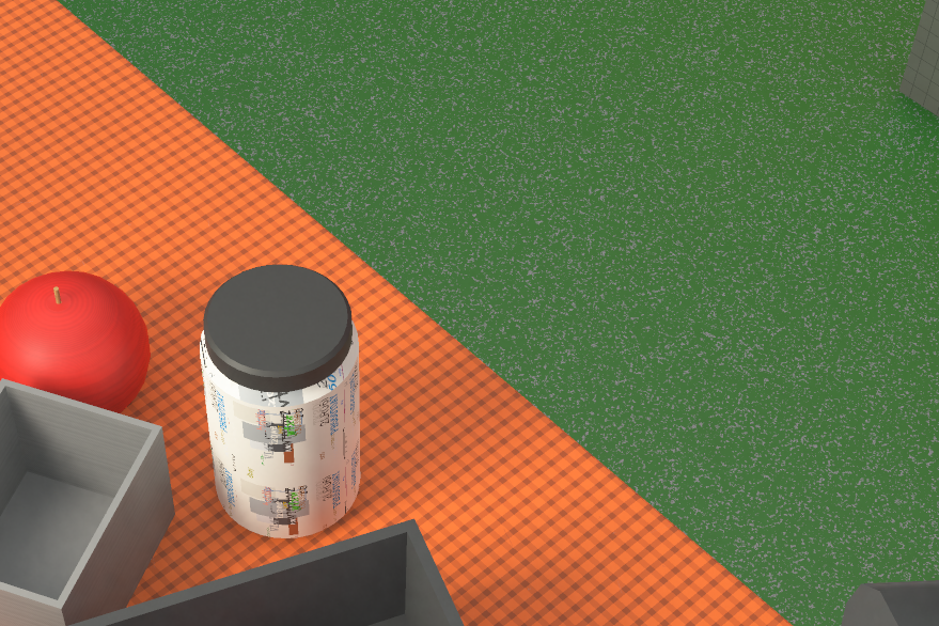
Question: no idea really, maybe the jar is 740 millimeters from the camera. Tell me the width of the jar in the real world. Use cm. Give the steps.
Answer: Distance ≈ 88.2 cm
Edges: (206, 402), (359, 399)
Apparent span = √((359 − 206)² + (402 − 399)²) = 153 px
Focal length ≈ 1860 px
Real span = distance × apparent span / focal length = 88.2 × 153 / 1860 = 7.3 cm
